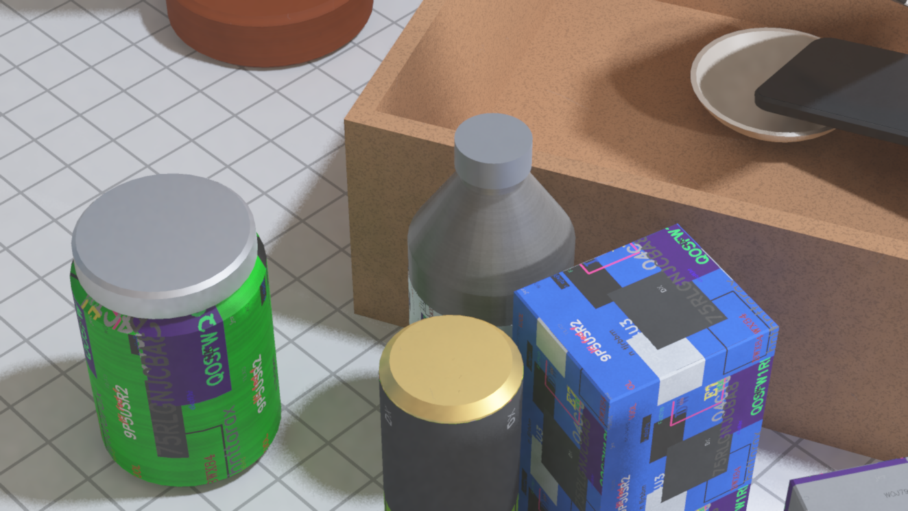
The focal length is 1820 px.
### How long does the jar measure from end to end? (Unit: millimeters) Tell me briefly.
The overall length of the jar works out to 136 mm.

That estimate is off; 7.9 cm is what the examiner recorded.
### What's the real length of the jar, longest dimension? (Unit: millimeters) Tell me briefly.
The overall length of the jar works out to 79 mm.

